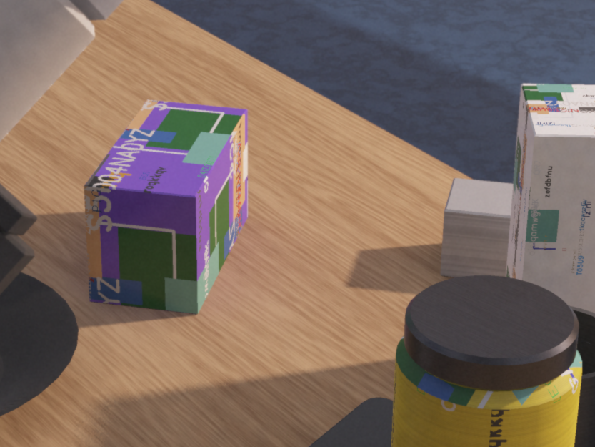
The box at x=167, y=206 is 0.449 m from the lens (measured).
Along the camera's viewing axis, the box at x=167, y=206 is 0.449 m out.
